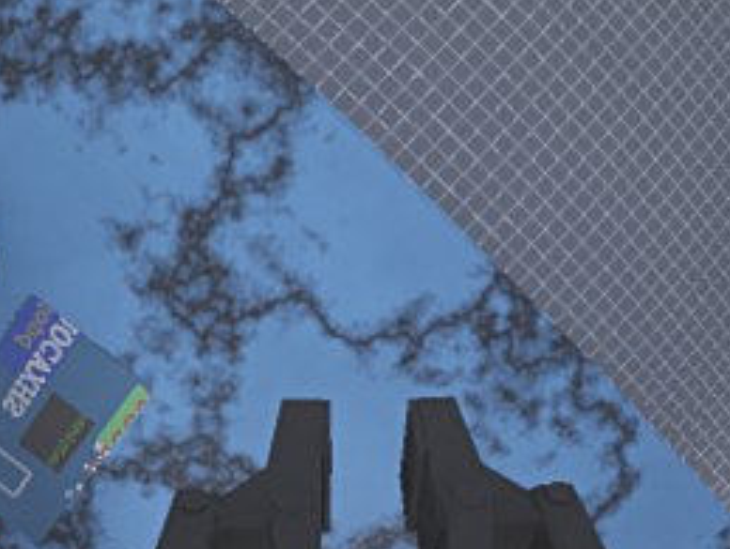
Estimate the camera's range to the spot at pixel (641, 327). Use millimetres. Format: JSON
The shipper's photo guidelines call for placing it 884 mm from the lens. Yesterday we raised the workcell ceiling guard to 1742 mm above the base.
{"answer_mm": 952}
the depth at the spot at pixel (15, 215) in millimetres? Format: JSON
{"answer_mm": 201}
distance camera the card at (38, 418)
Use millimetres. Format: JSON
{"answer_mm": 215}
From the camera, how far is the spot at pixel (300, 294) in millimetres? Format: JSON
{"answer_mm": 215}
